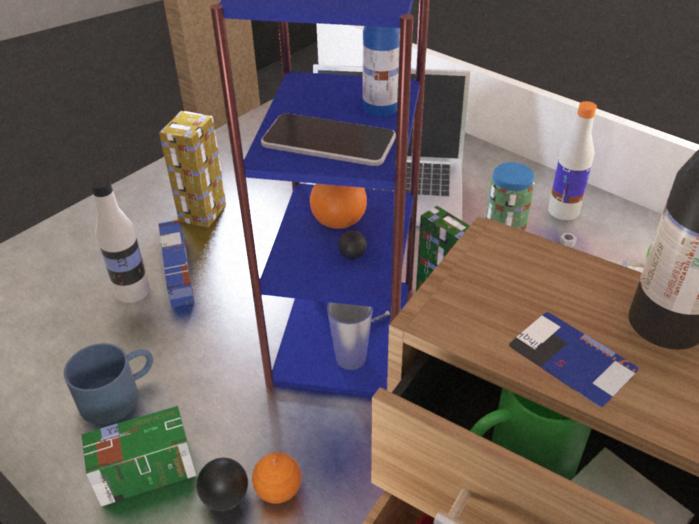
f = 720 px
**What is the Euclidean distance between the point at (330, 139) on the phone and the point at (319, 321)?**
40.2 cm.

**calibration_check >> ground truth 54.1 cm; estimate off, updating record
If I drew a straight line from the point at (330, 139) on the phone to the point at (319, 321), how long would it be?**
54.1 cm.

